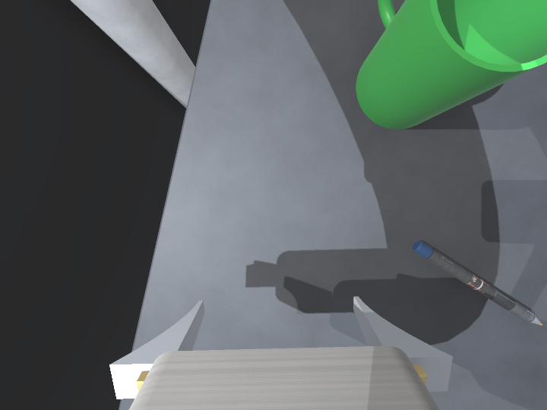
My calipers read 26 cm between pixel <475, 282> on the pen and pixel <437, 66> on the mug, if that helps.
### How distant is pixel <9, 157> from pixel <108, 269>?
48.6 cm

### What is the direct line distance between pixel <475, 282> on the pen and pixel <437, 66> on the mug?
26 cm

